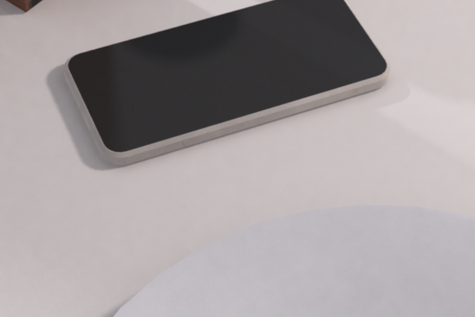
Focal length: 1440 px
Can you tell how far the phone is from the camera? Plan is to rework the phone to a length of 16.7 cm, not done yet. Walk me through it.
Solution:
True size ≈ 14.6 cm
Edge pixels: (82, 115), (365, 29)
Apparent size = √((365 - 82)² + (115 - 29)²) = 296 px
Depth = focal length × true size / apparent size = 1440 × 14.6 / 296 = 71.0 cm
